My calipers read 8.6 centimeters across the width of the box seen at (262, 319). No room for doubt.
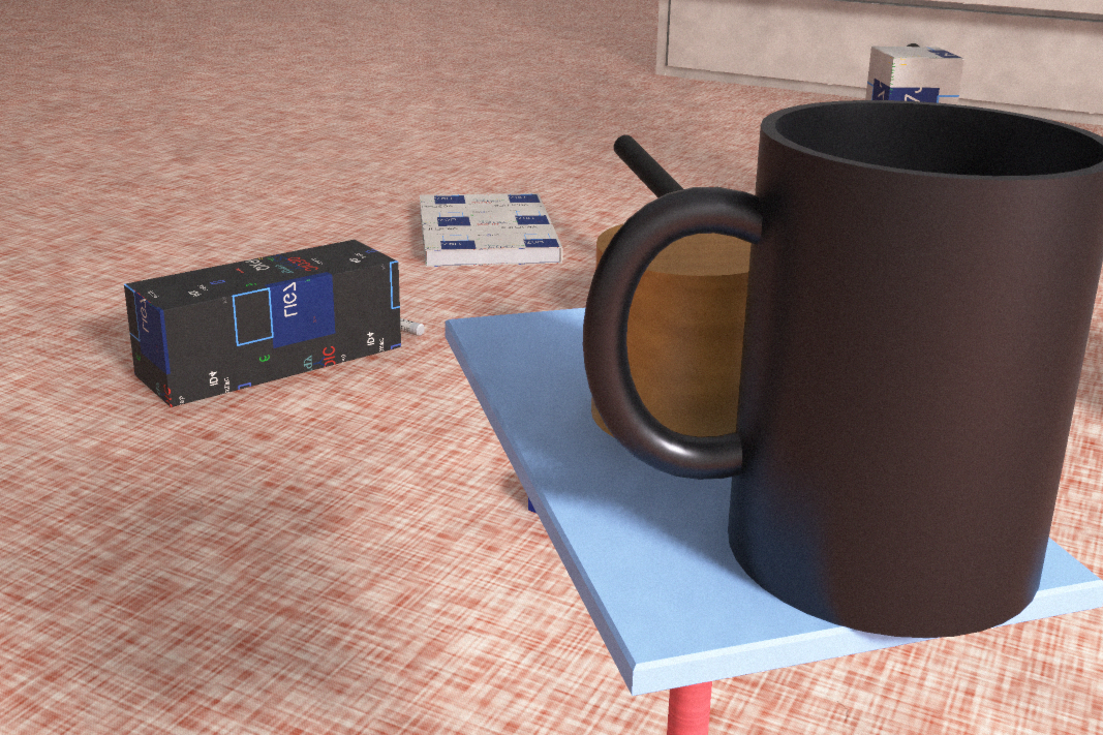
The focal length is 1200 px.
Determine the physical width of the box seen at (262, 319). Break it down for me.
Actual size ≈ 8.6 cm (from the question)
Answer: 8.6 cm
